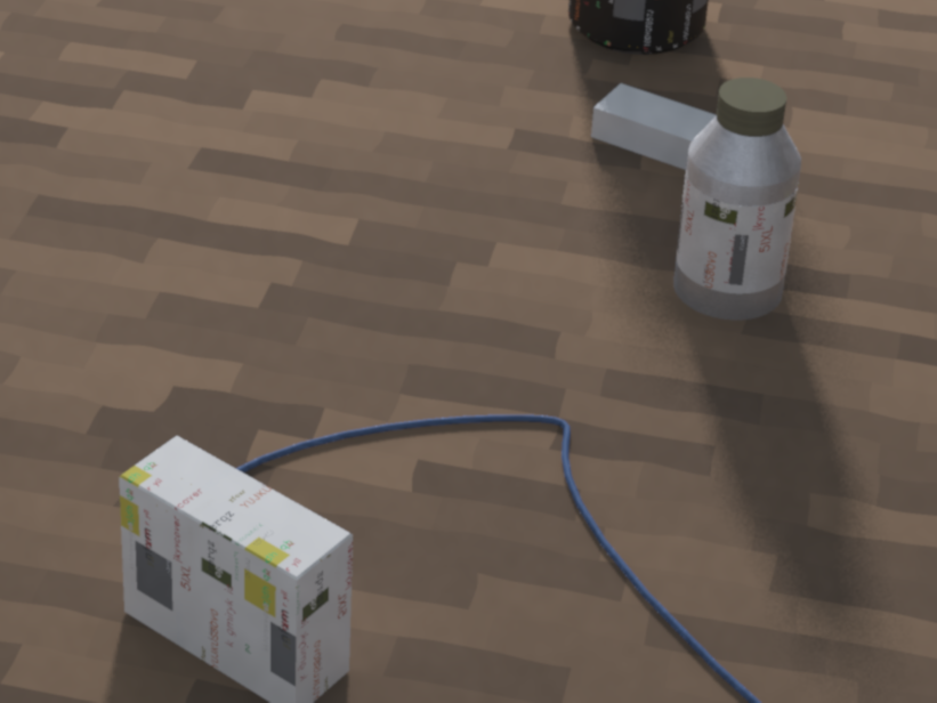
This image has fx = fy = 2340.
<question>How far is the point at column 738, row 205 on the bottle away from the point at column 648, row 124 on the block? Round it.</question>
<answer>15 centimeters</answer>
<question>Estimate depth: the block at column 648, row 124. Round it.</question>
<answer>118 centimeters</answer>
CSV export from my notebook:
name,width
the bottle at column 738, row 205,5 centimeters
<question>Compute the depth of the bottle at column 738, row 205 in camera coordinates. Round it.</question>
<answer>105 centimeters</answer>
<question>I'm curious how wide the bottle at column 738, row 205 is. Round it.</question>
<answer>5 centimeters</answer>
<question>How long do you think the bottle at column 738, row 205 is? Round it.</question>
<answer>11 centimeters</answer>
